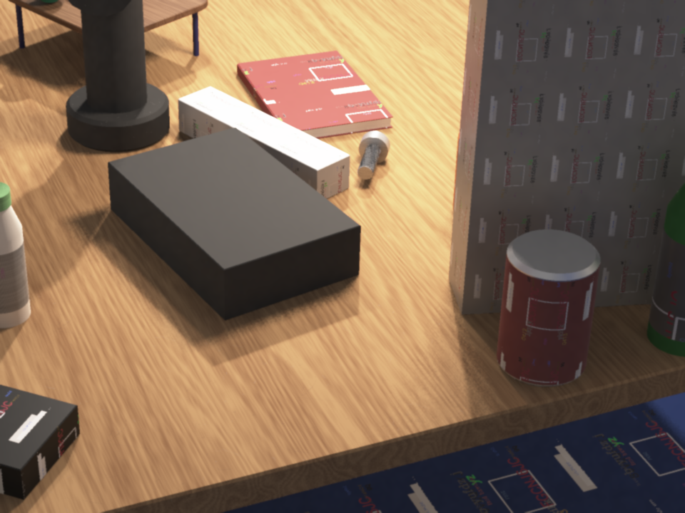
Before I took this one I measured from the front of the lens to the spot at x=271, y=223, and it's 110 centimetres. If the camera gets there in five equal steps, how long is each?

22 centimetres

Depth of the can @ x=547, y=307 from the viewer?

97.6 centimetres

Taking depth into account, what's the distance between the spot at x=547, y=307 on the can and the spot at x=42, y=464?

33.3 centimetres

